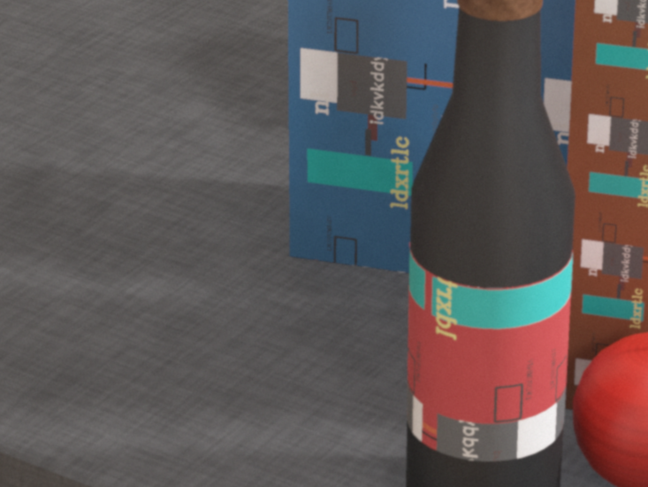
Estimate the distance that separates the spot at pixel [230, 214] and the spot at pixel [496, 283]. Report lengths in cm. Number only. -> 30.2
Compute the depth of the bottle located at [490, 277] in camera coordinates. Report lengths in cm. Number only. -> 101.1
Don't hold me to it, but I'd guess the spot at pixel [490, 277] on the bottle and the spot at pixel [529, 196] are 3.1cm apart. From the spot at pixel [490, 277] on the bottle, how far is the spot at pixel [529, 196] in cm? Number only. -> 3.3
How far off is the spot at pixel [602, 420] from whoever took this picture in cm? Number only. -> 107.2
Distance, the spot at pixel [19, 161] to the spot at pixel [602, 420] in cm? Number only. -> 38.1
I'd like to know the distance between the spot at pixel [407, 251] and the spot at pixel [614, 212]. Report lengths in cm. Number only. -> 16.1
